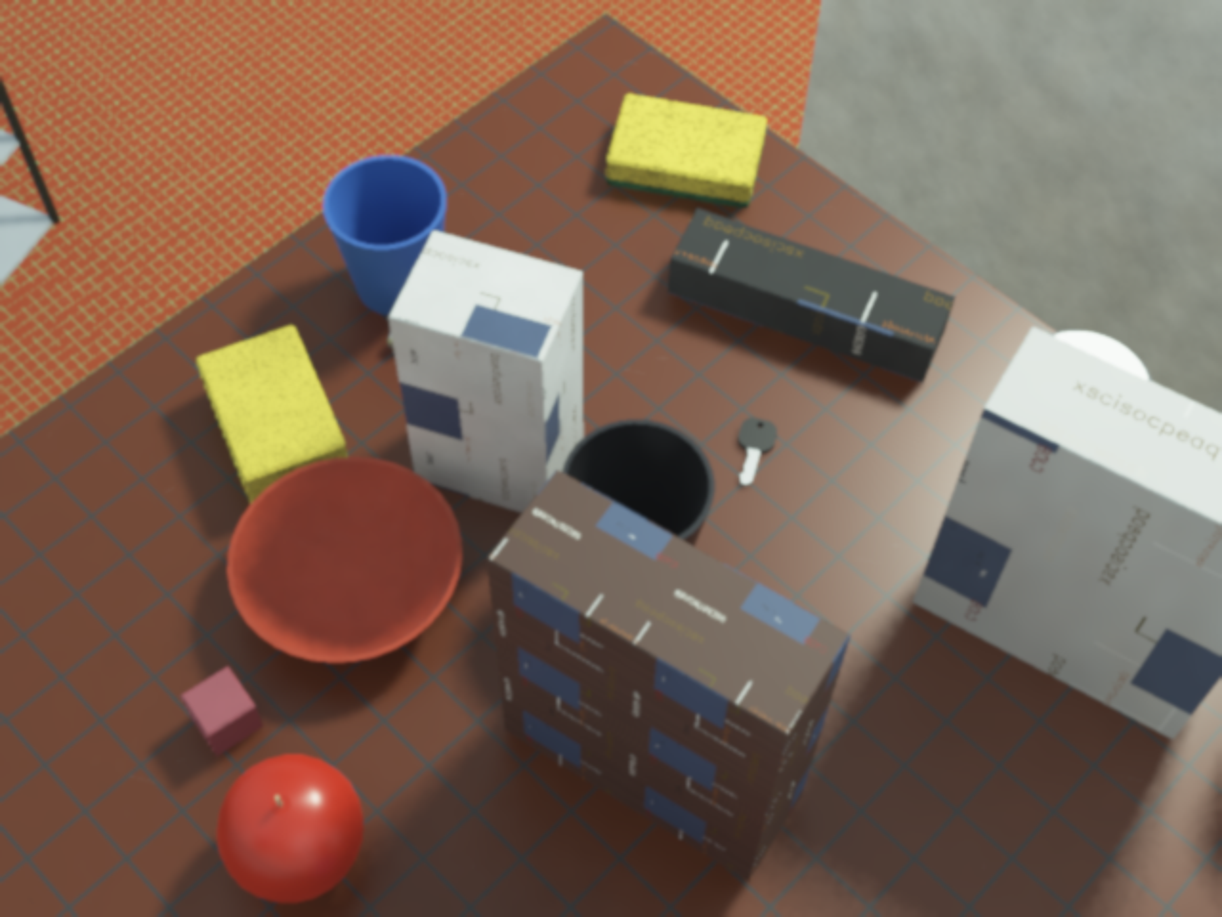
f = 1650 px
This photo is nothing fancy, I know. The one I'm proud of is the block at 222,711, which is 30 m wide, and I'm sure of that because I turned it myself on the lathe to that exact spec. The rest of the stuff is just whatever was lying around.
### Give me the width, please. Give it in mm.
It looks closer to 30 mm, so I'd double-check that 30 m.

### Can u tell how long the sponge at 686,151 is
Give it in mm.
99 mm

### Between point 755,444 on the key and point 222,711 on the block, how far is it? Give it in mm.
358 mm

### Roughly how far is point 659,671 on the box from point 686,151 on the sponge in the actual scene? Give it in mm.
492 mm

